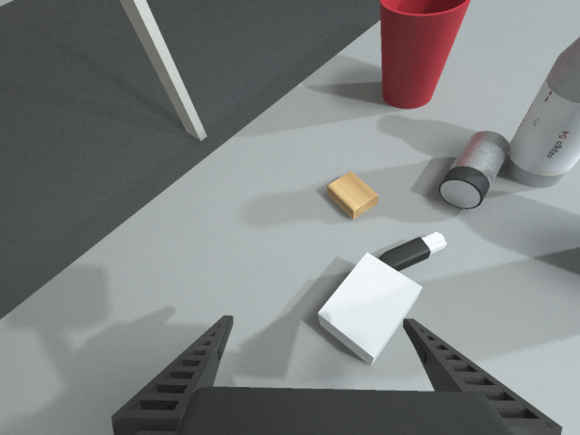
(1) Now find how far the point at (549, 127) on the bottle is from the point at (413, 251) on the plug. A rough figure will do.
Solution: Close to 13 cm.
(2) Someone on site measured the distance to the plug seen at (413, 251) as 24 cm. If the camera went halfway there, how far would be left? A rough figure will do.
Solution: That would be 12 cm.
